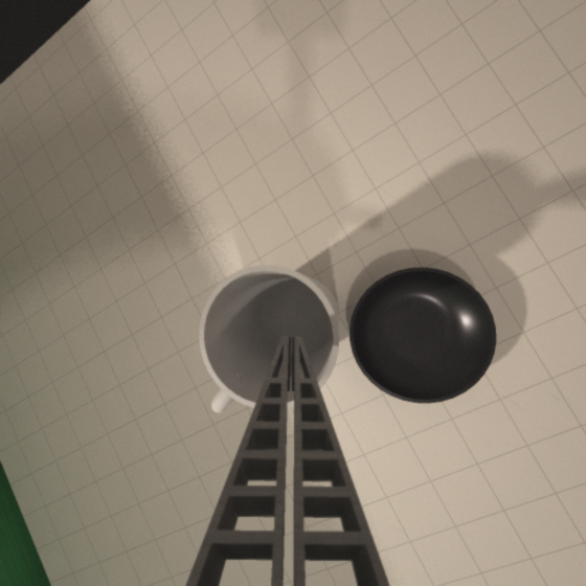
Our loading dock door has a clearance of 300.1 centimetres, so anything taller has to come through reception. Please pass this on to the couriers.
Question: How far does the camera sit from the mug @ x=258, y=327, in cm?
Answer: 22.7 centimetres

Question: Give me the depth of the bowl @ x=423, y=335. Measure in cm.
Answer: 20.9 centimetres

